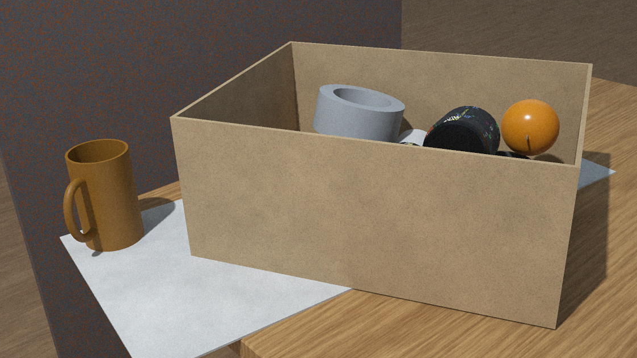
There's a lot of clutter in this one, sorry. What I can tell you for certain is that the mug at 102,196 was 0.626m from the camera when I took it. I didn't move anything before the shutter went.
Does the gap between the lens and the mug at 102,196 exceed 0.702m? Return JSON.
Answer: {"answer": false}
